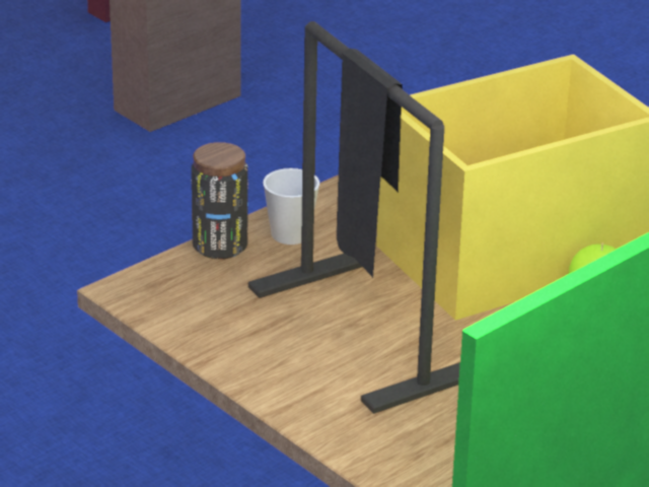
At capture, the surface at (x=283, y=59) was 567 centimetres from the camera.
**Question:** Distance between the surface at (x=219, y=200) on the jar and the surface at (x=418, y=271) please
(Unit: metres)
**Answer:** approximately 0.3 m

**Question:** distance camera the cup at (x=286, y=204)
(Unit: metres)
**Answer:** approximately 3.02 m

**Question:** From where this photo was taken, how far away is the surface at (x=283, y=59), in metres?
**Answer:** 5.67 m

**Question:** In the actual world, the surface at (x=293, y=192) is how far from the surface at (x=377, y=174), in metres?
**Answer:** approximately 0.42 m

